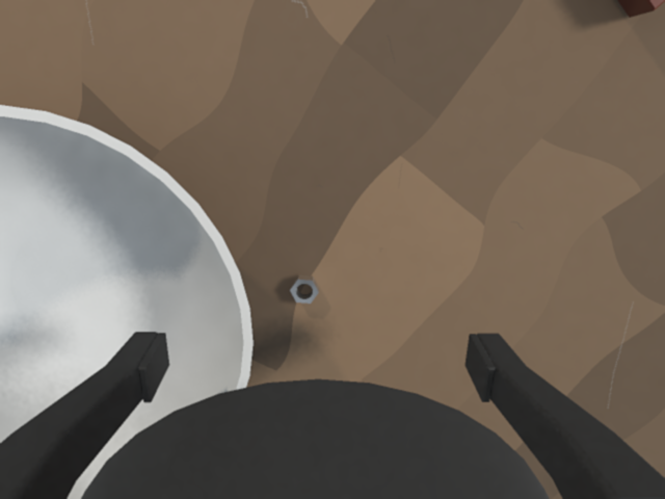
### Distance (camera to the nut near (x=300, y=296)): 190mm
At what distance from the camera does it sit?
That's 190mm.

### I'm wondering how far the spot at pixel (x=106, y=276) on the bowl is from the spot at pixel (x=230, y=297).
Straight line: 57mm.

